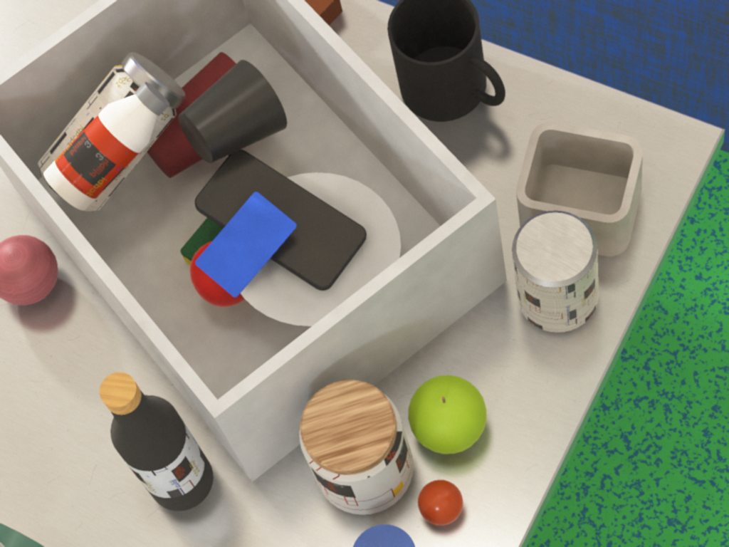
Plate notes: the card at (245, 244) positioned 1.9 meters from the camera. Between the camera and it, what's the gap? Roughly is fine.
1.9 meters
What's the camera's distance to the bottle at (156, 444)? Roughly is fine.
1.8 meters
